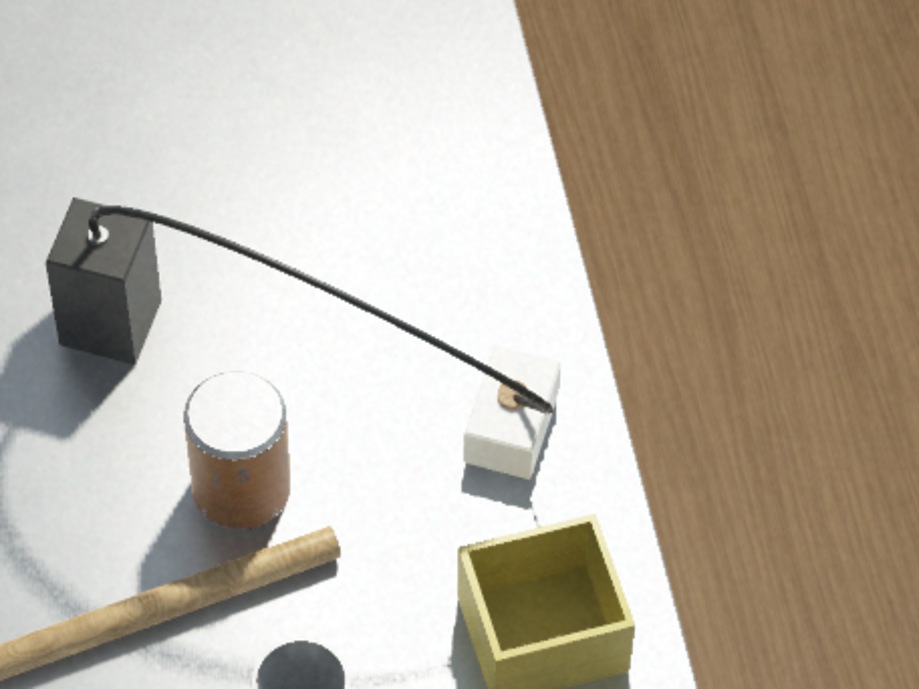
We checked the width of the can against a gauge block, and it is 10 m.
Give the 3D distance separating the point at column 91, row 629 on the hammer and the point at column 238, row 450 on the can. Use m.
0.17 m

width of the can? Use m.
That 10 m doesn't fit this picture. I'd estimate 0.07 m.

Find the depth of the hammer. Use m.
2.36 m

